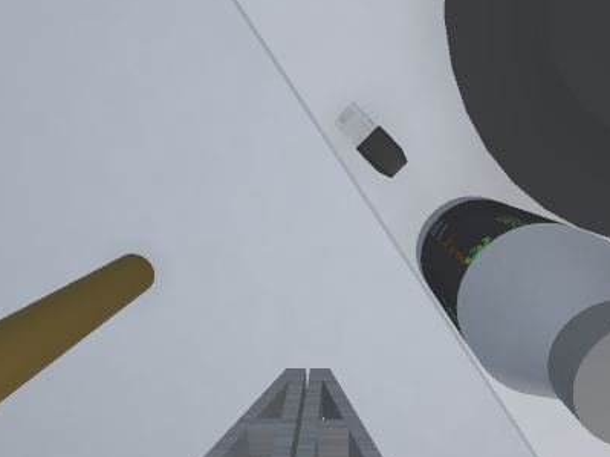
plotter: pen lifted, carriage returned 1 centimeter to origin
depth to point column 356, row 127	22 centimeters
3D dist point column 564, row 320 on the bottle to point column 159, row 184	104 centimeters
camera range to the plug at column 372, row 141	22 centimeters
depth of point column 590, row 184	22 centimeters
